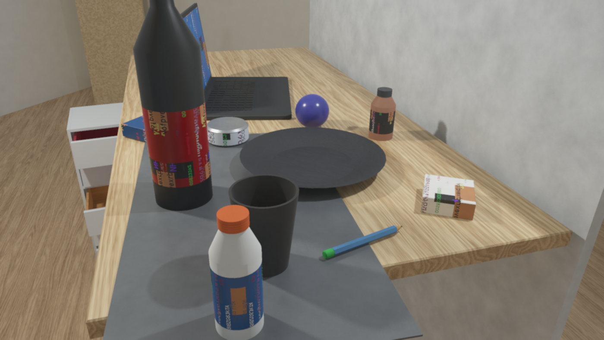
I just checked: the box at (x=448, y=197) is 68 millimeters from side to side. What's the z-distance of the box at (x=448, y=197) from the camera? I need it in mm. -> 614 millimeters
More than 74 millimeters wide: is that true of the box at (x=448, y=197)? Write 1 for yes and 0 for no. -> 0
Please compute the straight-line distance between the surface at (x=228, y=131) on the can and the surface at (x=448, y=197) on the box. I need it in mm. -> 387 millimeters
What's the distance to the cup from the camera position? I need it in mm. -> 454 millimeters
